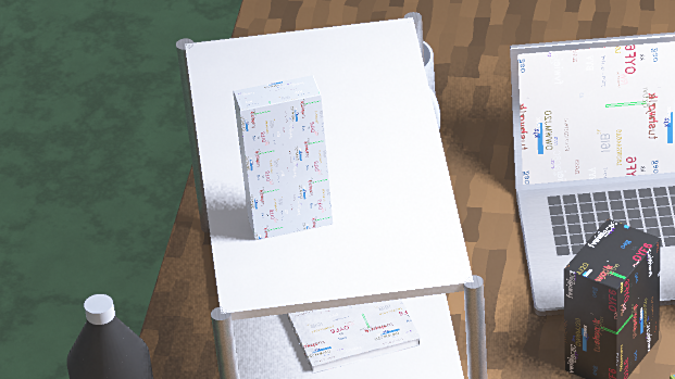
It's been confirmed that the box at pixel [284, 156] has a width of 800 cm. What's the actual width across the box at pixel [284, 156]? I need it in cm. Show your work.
800 cm can't be right, so I'll go by the picture.
Distance from the camera ≈ 297.0 cm
Endpoints: (241, 162), (325, 152)
Size in the image = √((325 - 241)² + (162 - 152)²) = 85 px
Focal length ≈ 2810 px
True size = distance from the camera · size in the image / focal length = 297.0 · 85 / 2810 = 9.0 cm
